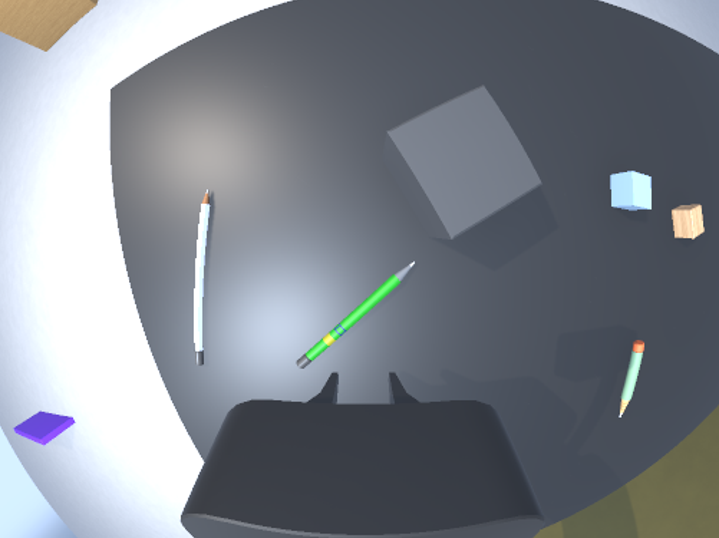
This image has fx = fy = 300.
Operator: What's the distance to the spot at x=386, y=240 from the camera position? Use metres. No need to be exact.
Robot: 0.21 metres.
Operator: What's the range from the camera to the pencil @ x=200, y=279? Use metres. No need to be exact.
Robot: 0.21 metres, roughly.
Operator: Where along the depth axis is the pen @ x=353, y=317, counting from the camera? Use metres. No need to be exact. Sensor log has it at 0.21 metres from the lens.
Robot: From what you told me, 0.21 metres.
